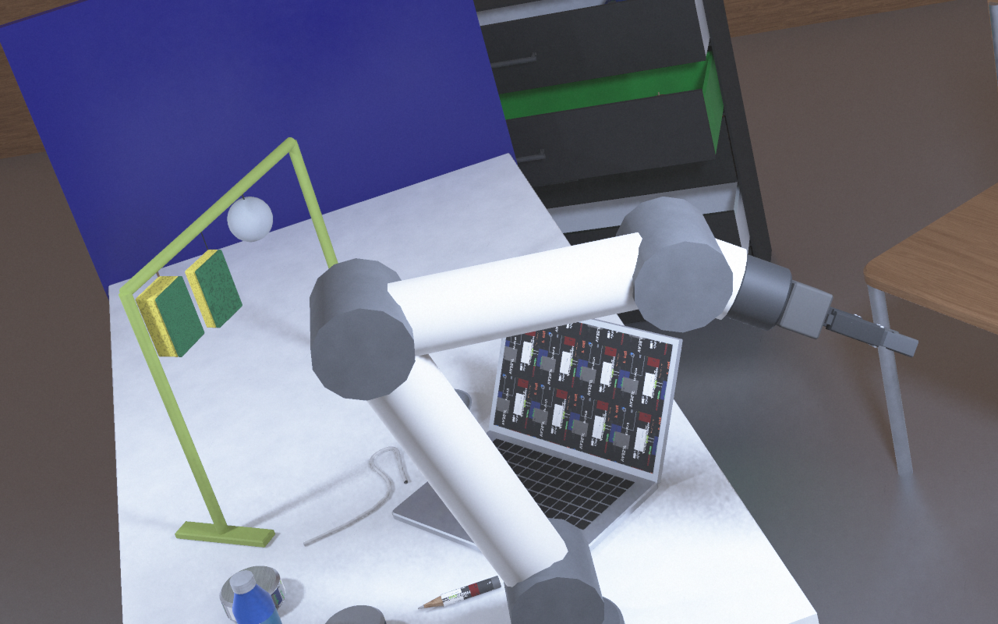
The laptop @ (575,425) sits 7.7 ft from the camera.
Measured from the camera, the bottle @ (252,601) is 6.8 ft away.
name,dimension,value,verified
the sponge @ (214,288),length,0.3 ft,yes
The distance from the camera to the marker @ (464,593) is 6.4 ft.
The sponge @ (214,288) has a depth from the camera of 7 ft.
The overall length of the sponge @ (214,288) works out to 0.3 ft.
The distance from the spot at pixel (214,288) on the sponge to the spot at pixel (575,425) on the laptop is 1.6 ft.
